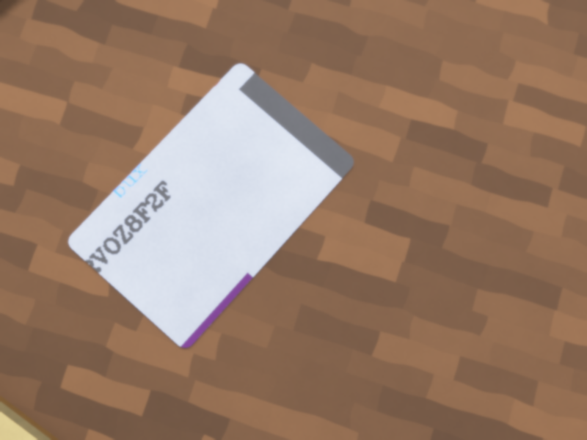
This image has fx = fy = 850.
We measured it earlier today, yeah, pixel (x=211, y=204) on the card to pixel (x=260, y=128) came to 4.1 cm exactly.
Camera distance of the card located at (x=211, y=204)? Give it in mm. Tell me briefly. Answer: 374mm.
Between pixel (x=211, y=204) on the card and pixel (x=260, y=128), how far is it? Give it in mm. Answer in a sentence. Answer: You said it's 41mm.
